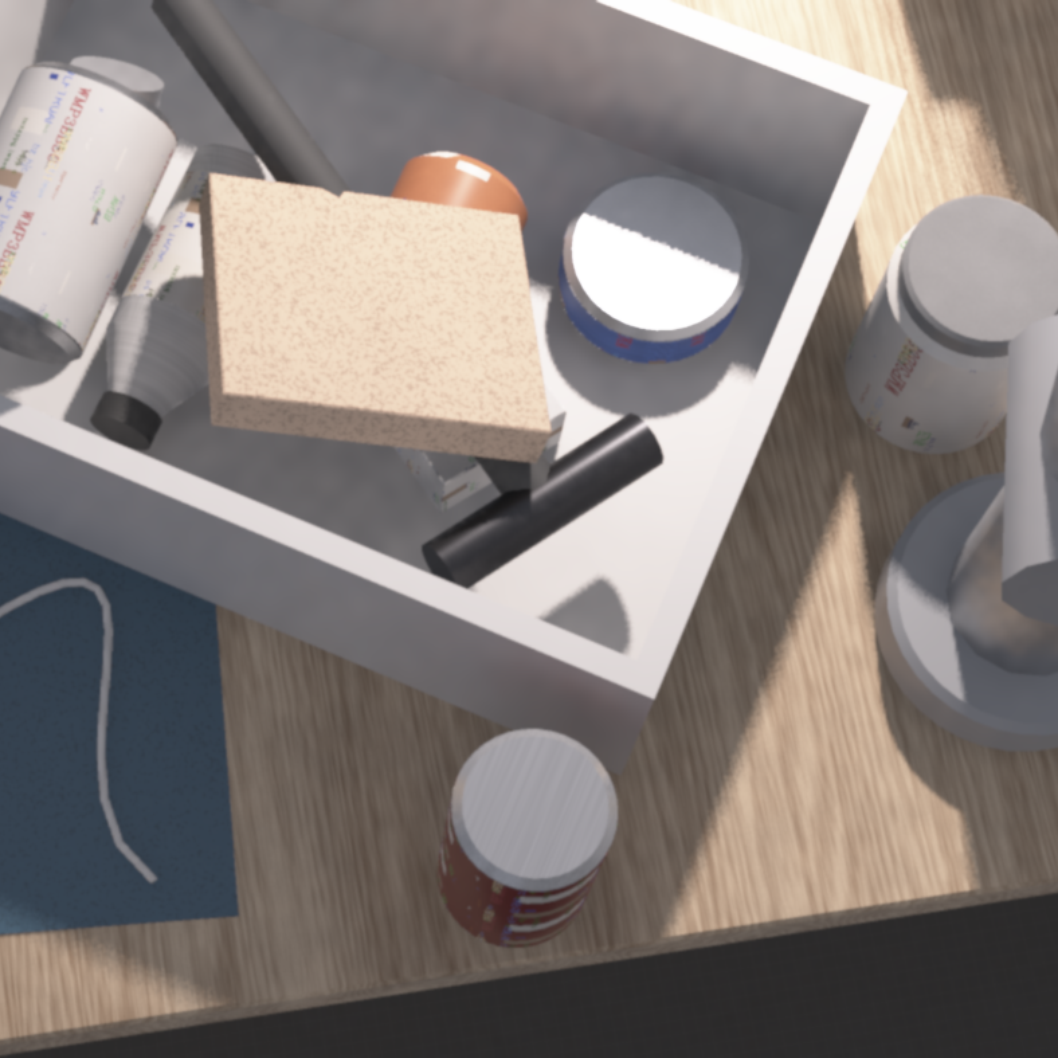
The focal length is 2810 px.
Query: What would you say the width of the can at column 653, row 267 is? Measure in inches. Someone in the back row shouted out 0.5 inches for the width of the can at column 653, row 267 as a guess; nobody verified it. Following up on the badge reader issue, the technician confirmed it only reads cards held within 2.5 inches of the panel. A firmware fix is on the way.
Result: 3.3 inches.
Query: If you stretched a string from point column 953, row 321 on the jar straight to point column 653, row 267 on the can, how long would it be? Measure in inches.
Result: 6.1 inches.
